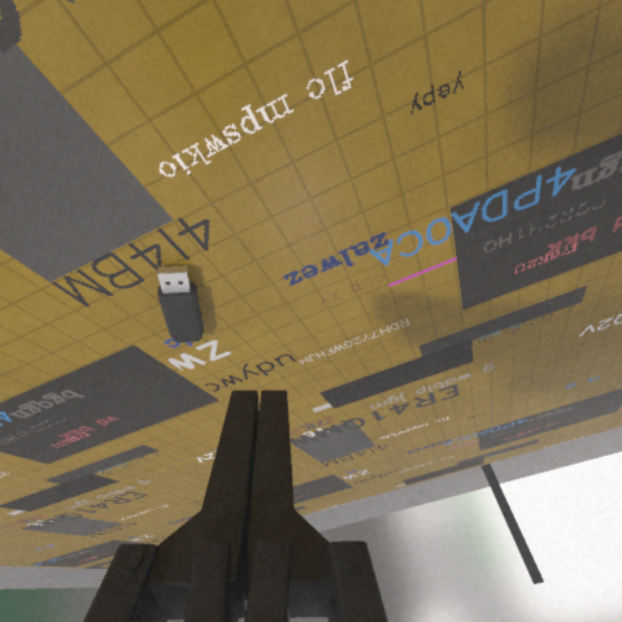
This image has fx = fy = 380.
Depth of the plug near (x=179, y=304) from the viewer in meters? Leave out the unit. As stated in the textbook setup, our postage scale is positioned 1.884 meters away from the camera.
0.172
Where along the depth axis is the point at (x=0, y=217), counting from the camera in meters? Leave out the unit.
0.135
